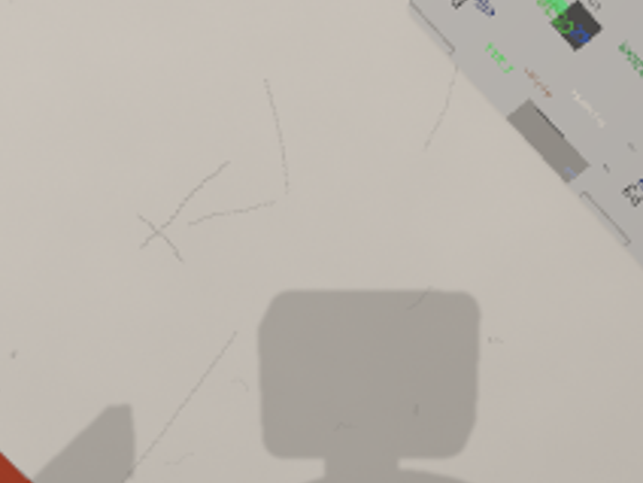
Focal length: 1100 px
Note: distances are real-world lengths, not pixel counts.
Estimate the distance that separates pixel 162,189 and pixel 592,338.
0.09m
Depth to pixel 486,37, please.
0.193m
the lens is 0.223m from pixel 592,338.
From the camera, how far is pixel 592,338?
0.223m
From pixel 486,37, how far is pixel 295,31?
0.034m
